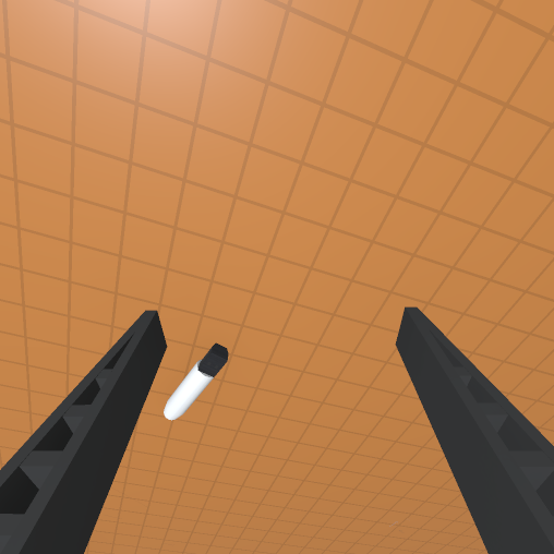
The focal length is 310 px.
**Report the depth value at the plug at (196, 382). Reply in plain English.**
Somewhere near 133 millimeters.

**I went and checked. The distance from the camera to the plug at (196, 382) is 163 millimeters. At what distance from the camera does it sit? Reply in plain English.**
The depth is 163 millimeters.

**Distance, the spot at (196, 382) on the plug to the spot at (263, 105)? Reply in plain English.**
135 millimeters

